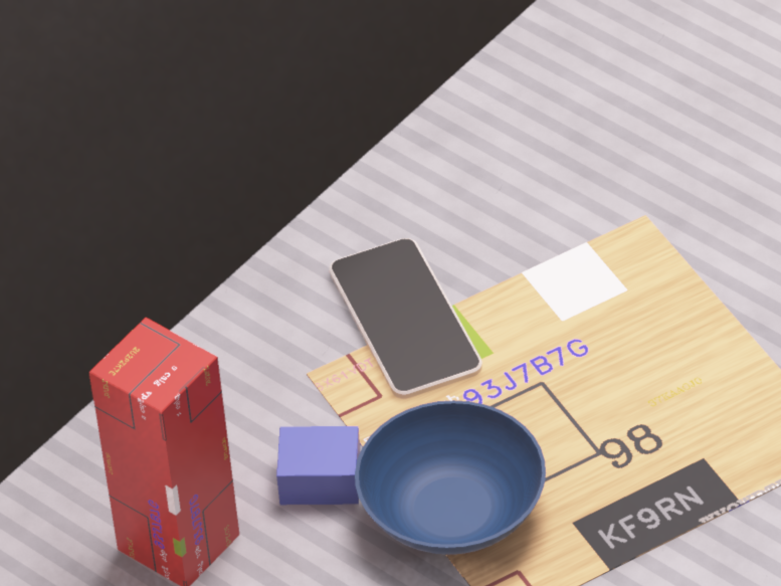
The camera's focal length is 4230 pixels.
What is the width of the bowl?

About 15 cm across.

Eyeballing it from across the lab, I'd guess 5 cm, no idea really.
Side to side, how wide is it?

Around 15 cm, I'd say.

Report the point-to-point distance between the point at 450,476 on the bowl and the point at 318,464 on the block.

Somewhere around 11 cm.

